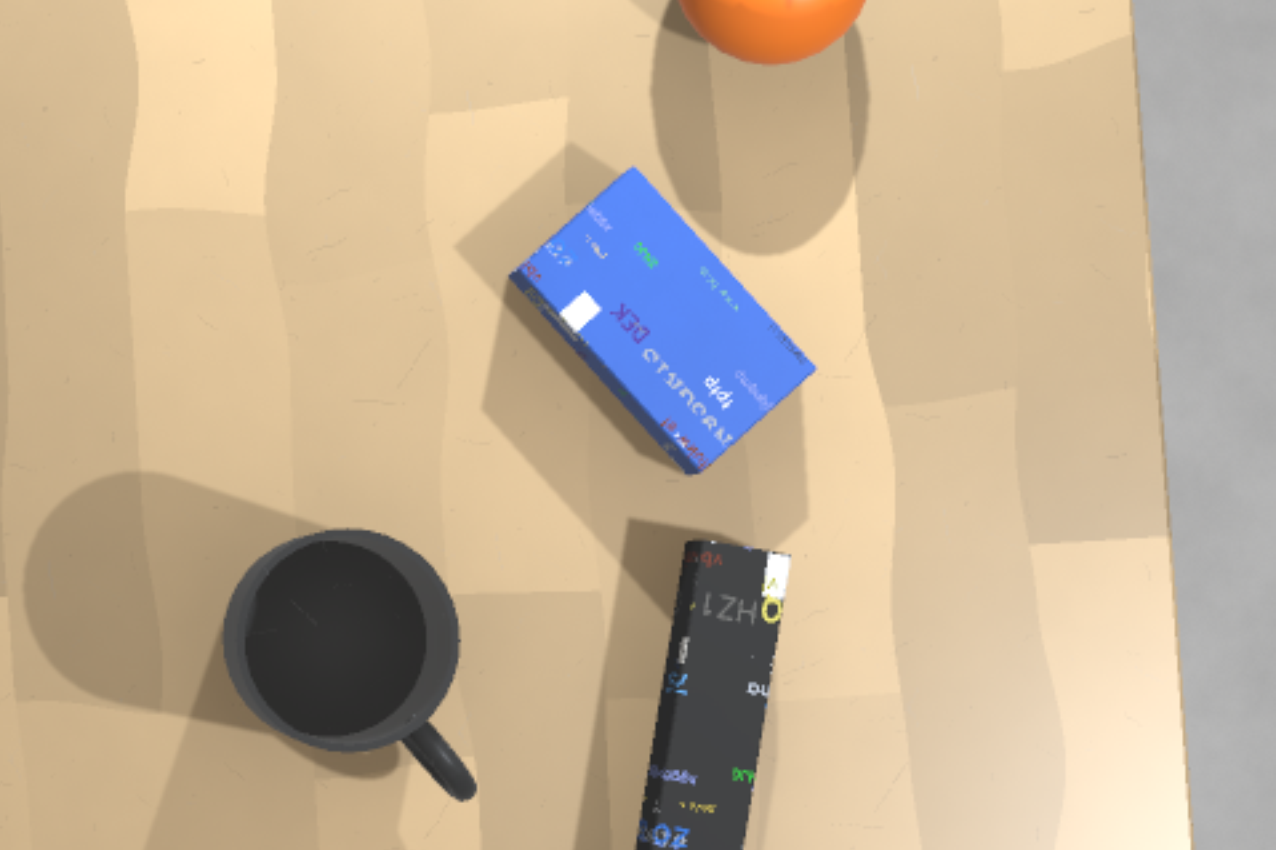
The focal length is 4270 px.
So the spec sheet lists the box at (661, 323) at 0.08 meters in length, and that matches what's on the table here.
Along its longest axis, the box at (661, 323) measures 0.08 meters.
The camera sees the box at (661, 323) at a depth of 1.25 meters.
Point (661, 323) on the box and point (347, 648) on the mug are 0.13 meters apart.
